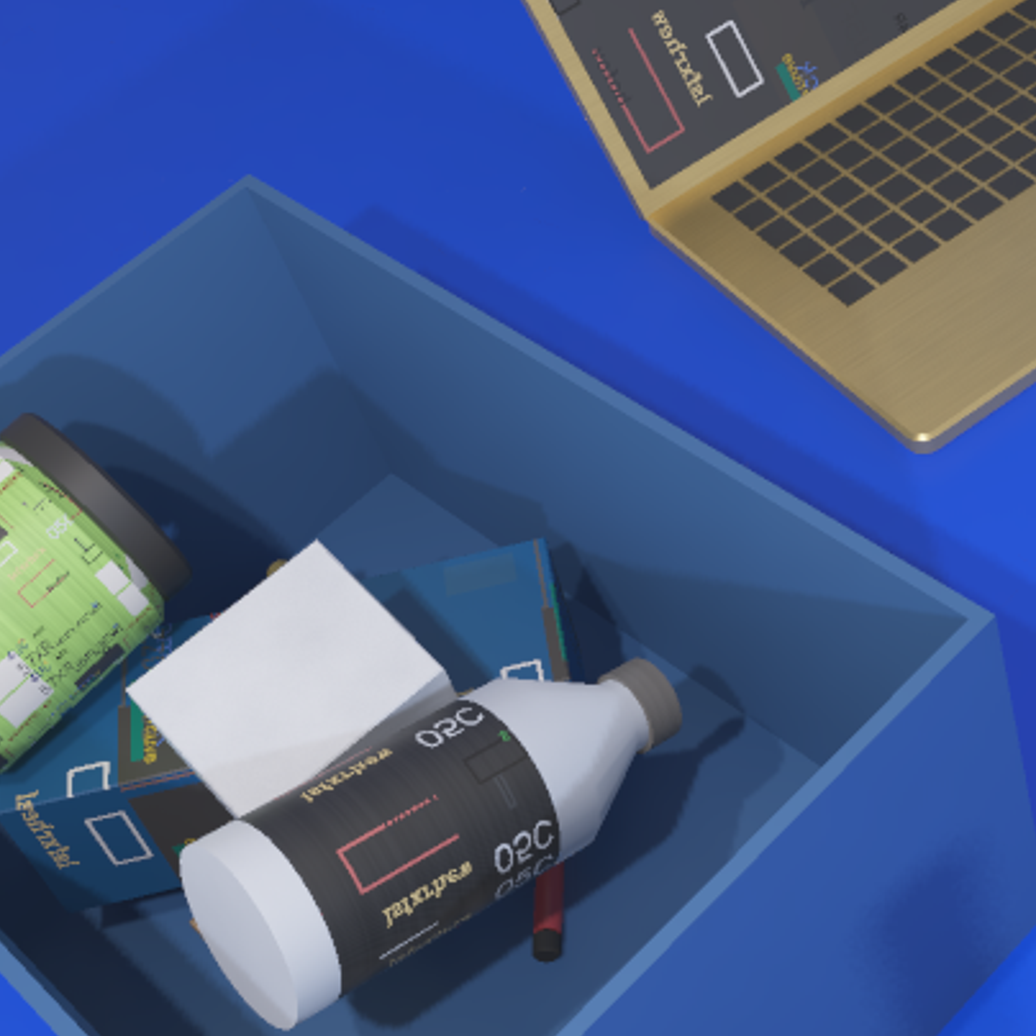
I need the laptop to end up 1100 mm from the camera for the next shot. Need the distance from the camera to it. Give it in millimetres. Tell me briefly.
Measured from the camera, the laptop is 1018 mm away.
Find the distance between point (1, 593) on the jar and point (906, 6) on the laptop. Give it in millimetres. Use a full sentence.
Measured in 3D, the distance from point (1, 593) on the jar to point (906, 6) on the laptop is 554 mm.
